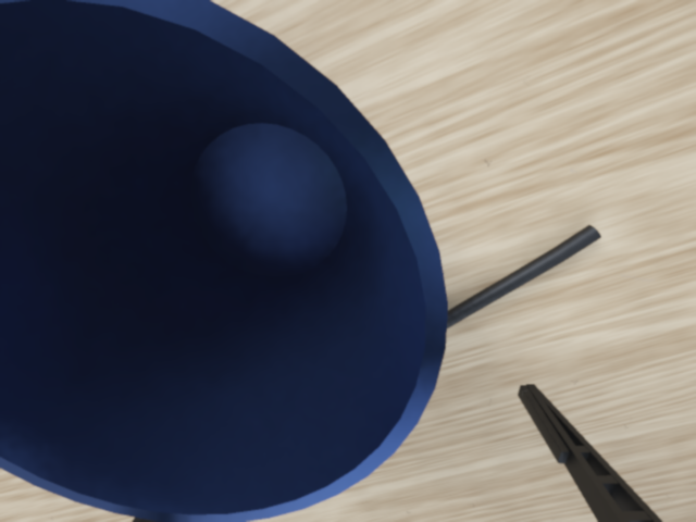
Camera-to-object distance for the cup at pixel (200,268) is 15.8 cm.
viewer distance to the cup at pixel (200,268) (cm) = 15.8
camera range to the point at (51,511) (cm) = 26.9
